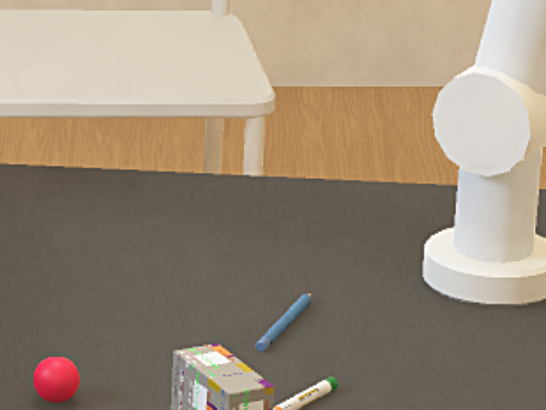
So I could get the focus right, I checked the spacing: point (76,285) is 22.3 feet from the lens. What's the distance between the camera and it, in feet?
It's 22.3 feet away.

